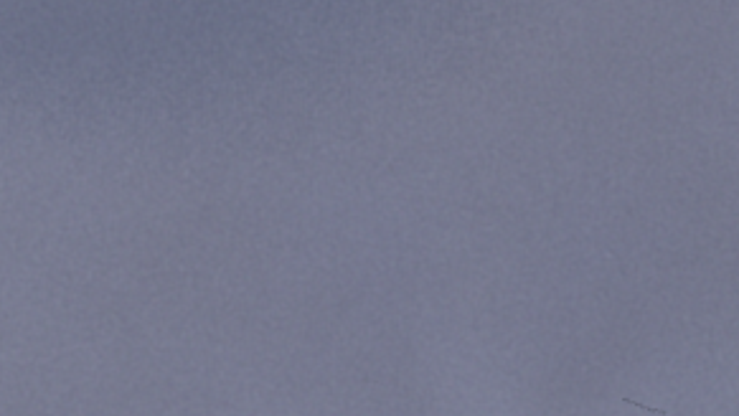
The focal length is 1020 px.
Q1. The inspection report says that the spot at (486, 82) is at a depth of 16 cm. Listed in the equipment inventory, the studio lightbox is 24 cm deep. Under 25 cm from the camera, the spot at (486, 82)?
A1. Yes

